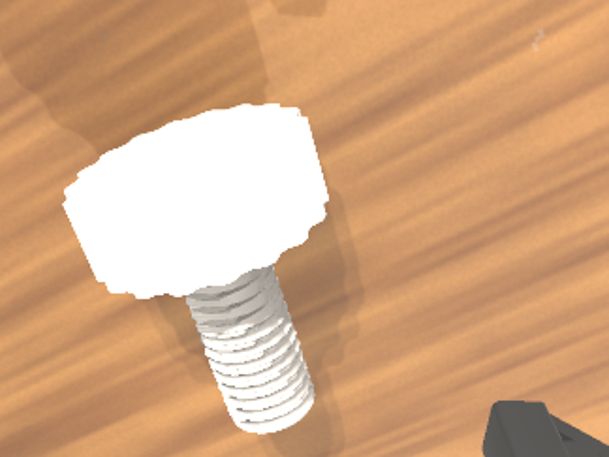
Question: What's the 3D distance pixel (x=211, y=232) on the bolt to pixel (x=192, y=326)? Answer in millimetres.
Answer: roughly 55 mm

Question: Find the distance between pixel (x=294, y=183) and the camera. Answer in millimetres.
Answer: roughly 112 mm

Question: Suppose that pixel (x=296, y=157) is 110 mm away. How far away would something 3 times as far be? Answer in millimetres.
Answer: 330 mm

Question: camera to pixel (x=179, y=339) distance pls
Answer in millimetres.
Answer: roughly 154 mm

